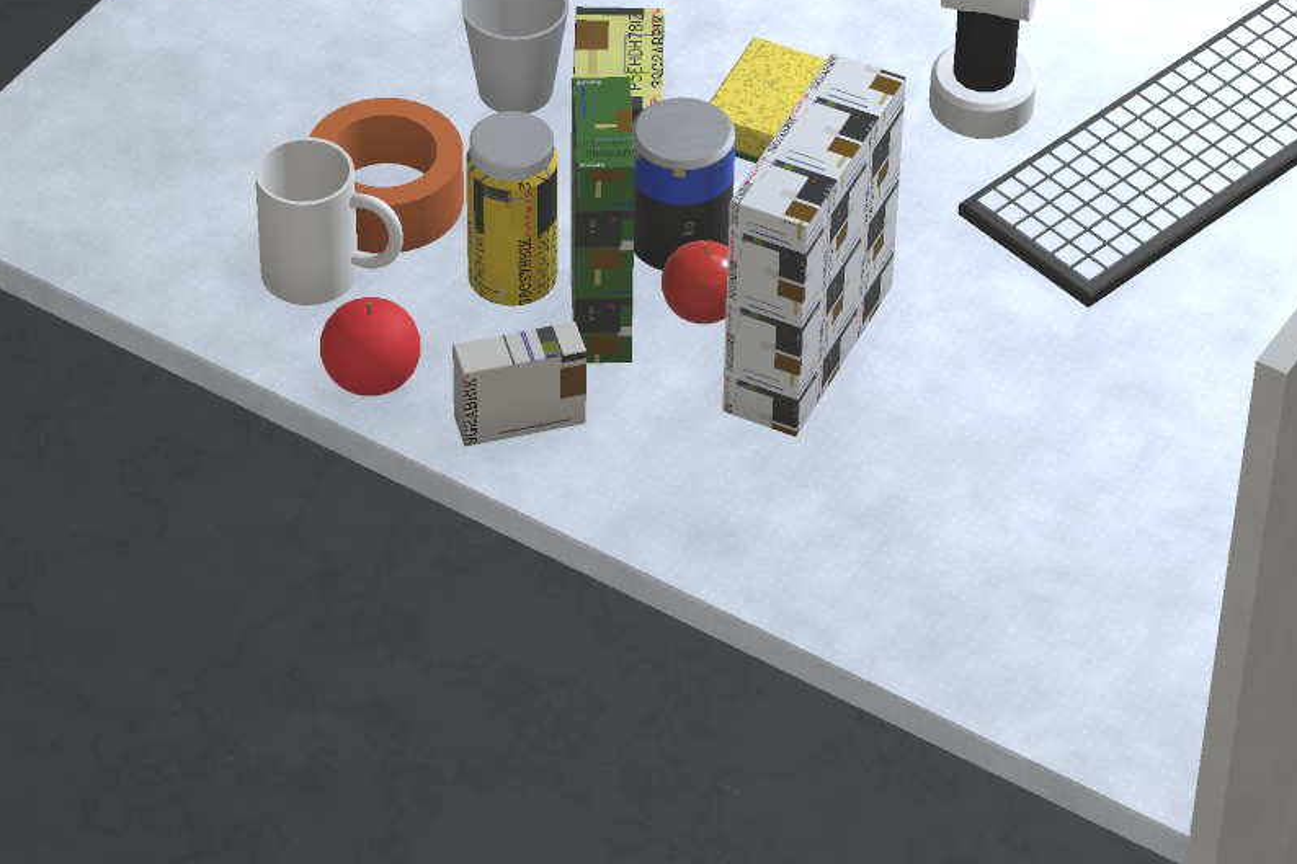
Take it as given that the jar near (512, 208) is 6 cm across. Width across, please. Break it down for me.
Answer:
Physical size = 6.0 cm (from the question)
So the width is 6.0 cm.
